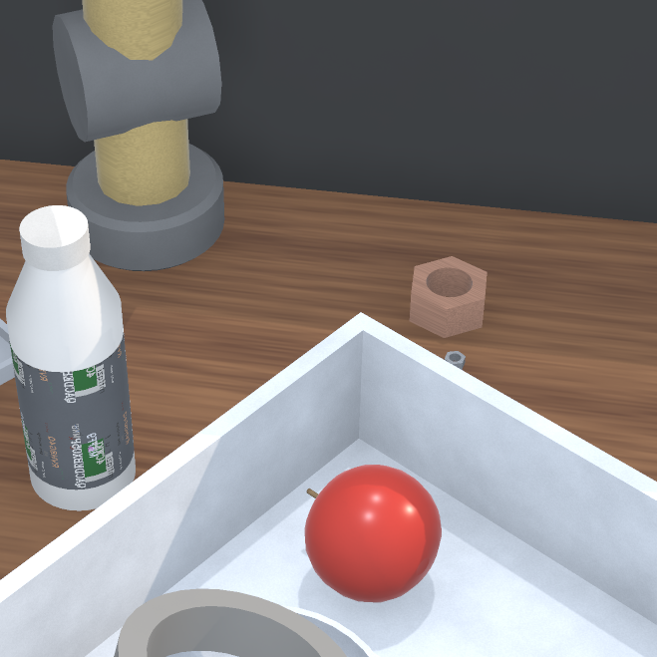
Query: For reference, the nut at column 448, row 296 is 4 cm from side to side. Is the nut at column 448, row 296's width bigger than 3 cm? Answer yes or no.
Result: yes
